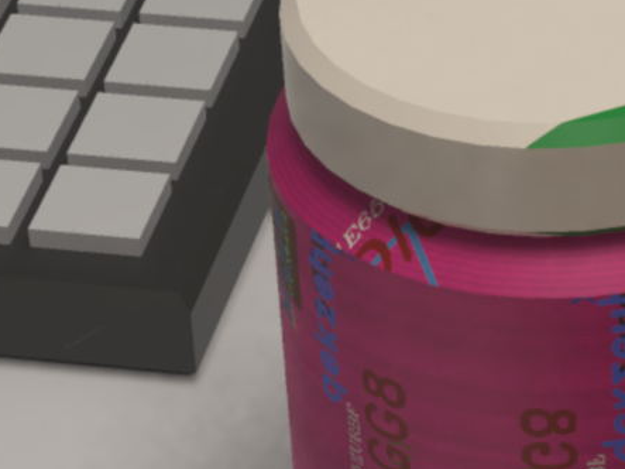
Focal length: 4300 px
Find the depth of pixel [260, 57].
Roughly 63.5 cm.
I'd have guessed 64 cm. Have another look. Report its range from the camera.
Roughly 63.5 cm.
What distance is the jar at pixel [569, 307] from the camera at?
Roughly 47.5 cm.
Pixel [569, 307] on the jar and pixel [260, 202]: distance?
Roughly 14.9 cm.
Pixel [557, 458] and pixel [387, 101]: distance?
Roughly 4.7 cm.
